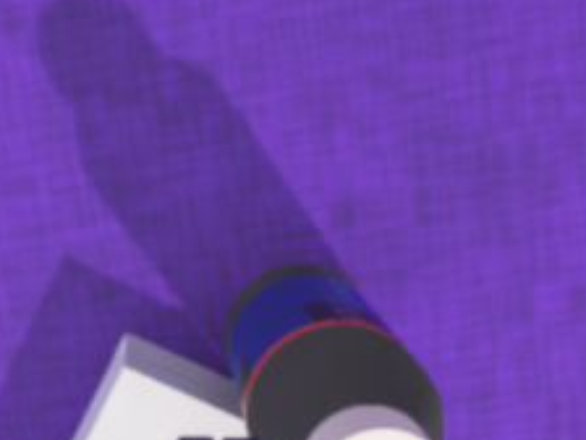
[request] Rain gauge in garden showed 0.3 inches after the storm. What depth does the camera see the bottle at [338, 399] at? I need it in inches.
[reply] 8.4 inches
